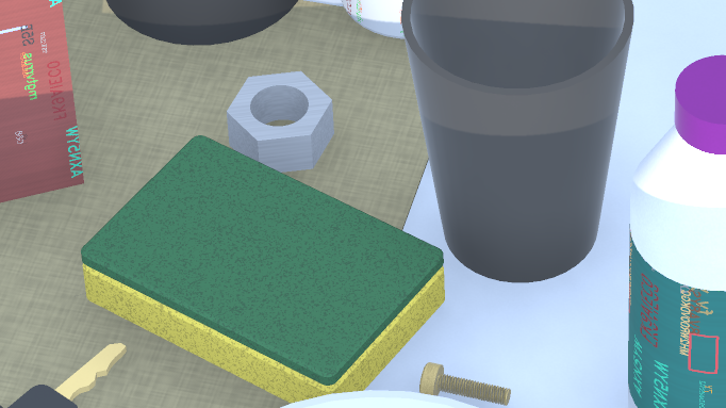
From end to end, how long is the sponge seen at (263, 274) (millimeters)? 107
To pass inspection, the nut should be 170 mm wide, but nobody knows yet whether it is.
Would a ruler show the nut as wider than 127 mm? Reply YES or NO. NO.
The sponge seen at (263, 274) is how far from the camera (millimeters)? 1294
